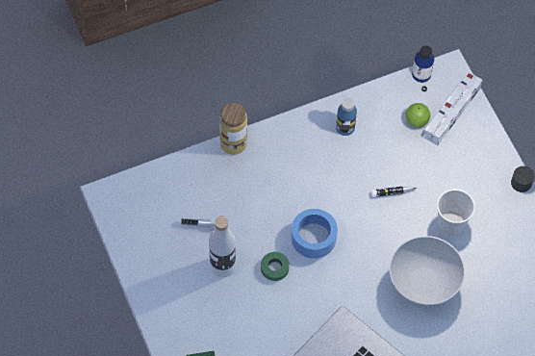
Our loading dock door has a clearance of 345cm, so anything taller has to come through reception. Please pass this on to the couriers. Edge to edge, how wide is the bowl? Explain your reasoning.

Distance from the camera ≈ 364.7 cm
Edge pixels: (400, 244), (453, 297)
Size in the image = sqrt((453 - 400)^2 + (297 - 244)^2) = 75 px
Focal length ≈ 1580 px
Real size = distance from the camera * size in the image / focal length = 364.7 * 75 / 1580 = 17.3 cm
